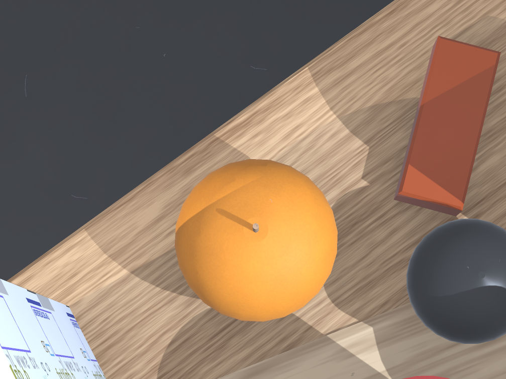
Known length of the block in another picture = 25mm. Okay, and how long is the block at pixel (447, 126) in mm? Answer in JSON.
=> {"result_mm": 82}
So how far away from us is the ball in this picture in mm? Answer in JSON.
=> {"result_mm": 468}
